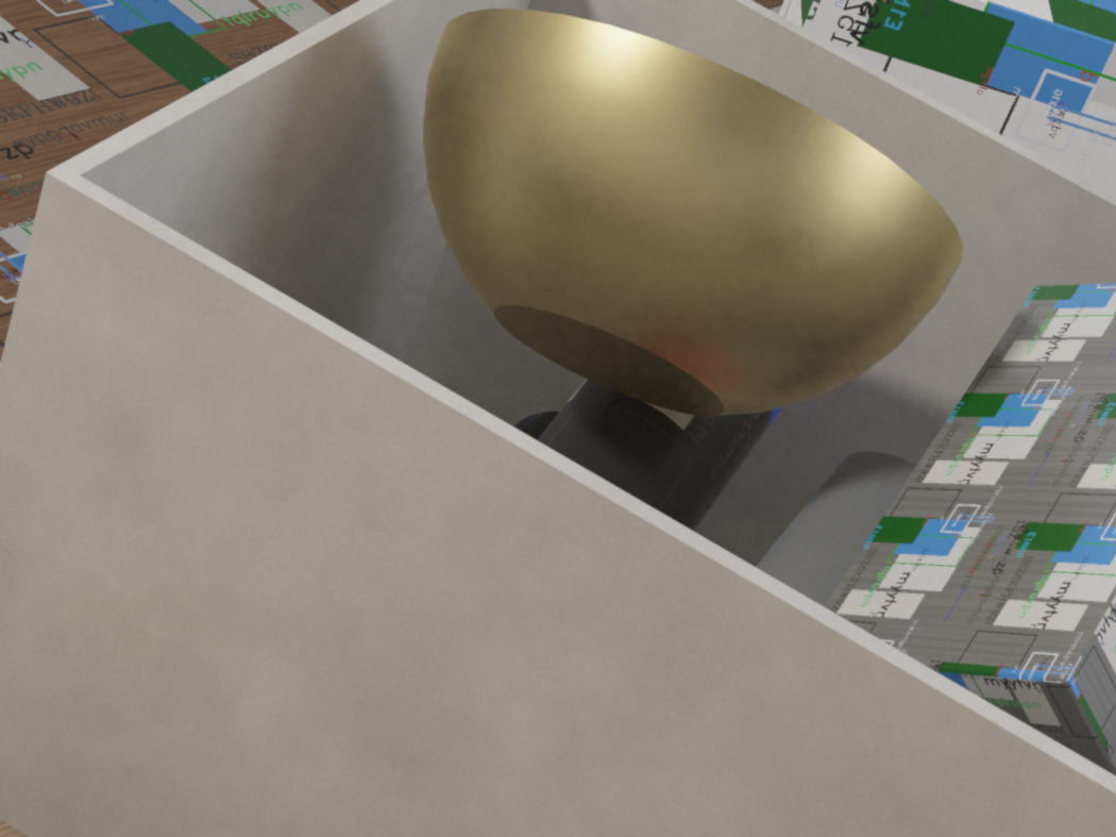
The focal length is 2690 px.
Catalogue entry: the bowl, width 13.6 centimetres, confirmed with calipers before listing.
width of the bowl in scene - 13.6 centimetres.
